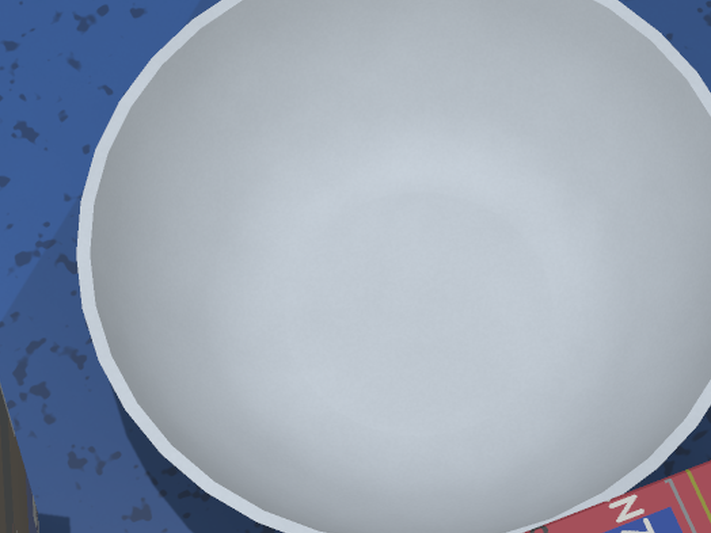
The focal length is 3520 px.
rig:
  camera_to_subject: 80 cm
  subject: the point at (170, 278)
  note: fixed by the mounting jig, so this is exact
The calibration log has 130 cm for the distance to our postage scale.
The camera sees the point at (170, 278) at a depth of 80 cm.
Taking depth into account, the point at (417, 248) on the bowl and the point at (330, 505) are 7.3 cm apart.
